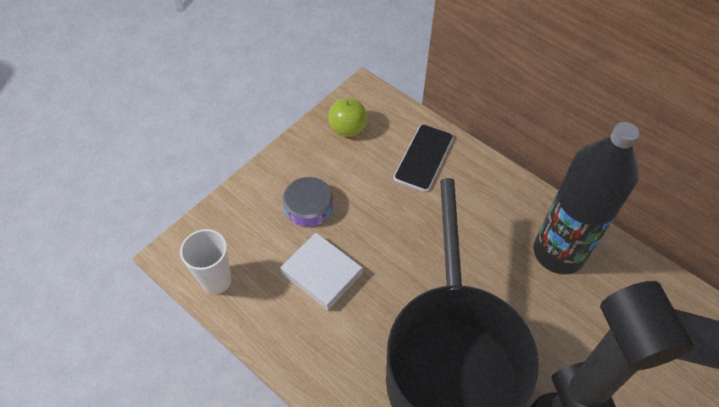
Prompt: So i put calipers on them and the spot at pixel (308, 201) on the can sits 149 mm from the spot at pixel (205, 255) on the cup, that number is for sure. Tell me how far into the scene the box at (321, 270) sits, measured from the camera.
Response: ~789 mm.

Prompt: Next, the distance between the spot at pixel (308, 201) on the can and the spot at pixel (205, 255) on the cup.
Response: 149 mm.

